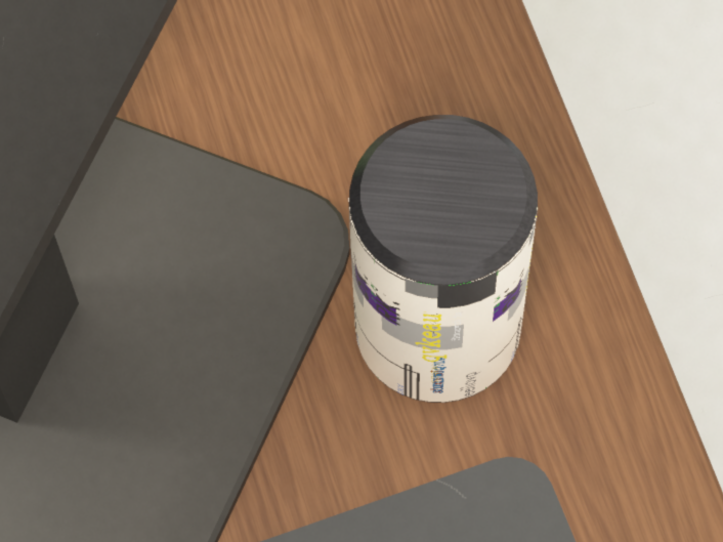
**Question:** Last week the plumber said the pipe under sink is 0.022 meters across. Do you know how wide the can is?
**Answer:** approx. 0.063 meters

